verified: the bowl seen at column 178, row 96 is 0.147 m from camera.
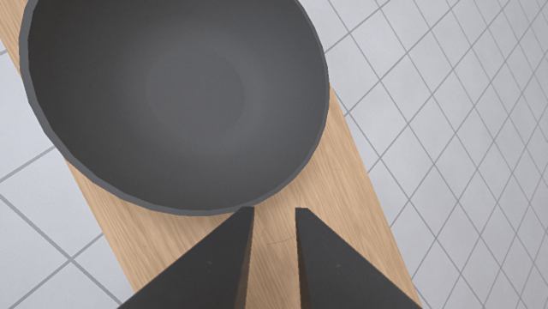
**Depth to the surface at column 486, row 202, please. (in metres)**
0.267 m.

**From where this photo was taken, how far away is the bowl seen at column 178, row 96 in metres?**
0.147 m.

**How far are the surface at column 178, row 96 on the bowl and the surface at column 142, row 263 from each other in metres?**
0.093 m.

